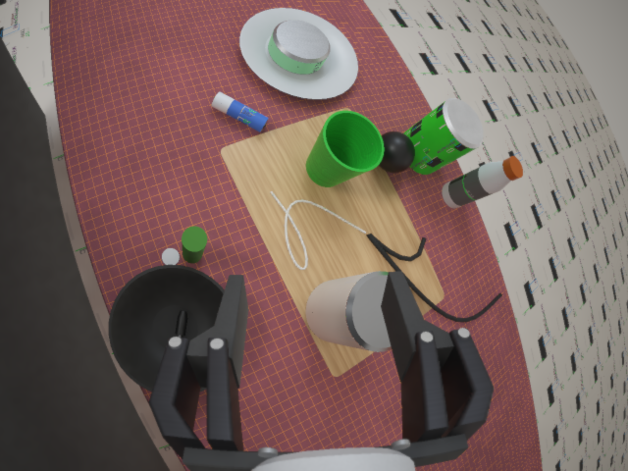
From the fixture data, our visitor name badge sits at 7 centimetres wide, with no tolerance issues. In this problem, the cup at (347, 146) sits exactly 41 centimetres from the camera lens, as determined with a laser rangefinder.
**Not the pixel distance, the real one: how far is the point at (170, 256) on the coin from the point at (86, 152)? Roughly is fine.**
16 centimetres

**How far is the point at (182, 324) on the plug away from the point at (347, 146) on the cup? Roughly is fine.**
It comes to 28 centimetres.

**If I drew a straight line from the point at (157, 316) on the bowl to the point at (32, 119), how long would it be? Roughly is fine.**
92 centimetres

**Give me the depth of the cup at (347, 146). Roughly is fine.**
It's 41 centimetres.

